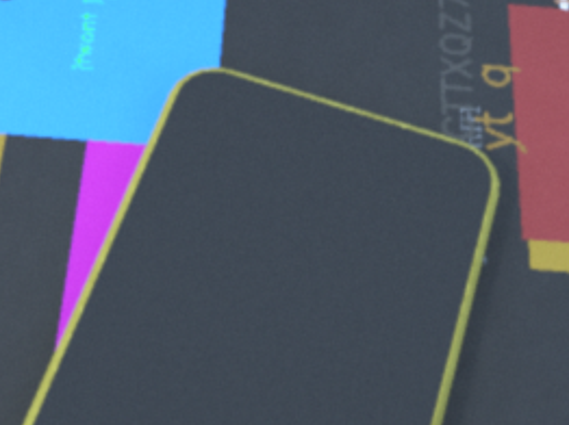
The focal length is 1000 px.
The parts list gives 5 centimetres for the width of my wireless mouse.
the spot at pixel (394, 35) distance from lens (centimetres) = 24
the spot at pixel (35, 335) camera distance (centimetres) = 20
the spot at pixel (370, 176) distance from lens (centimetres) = 22
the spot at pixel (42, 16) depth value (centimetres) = 24
